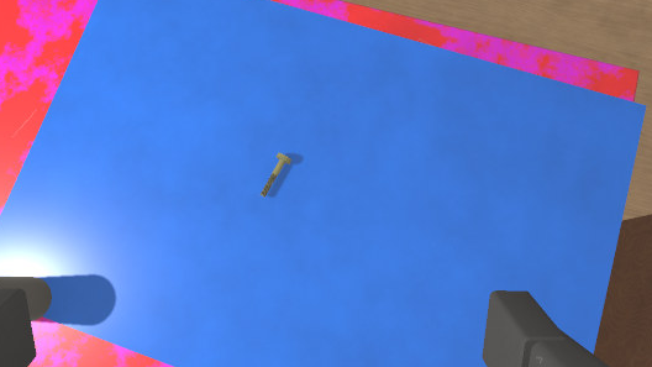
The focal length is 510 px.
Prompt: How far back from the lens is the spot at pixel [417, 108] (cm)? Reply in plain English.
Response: Roughly 40.8cm from the viewpoint.

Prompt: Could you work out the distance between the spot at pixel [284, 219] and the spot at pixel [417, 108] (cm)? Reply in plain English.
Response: Close to 13.8cm.

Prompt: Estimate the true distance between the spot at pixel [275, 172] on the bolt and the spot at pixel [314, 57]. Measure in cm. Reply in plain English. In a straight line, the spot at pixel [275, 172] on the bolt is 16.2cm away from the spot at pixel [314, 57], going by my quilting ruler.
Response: 16.2cm

